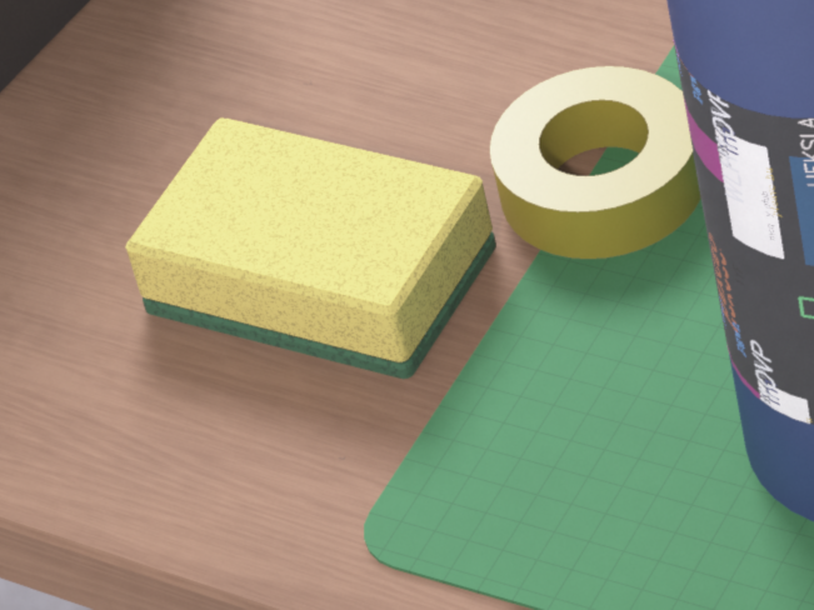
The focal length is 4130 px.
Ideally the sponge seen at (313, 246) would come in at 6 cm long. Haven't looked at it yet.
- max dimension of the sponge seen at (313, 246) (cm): 9
